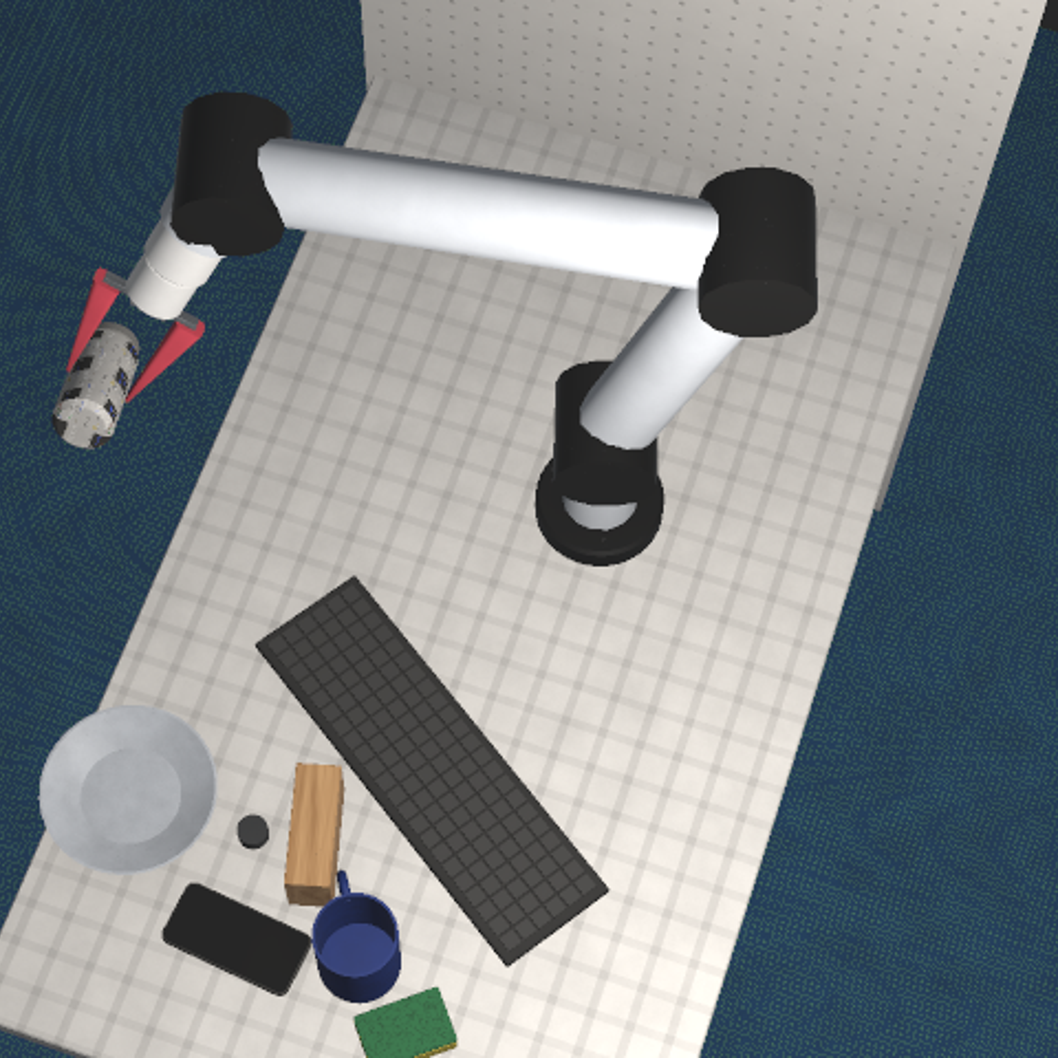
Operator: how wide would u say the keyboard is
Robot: about 0.4 ft
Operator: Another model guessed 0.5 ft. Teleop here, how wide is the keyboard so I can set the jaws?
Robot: about 0.4 ft
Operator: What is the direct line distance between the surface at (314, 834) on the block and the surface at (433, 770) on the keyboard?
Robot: about 0.5 ft
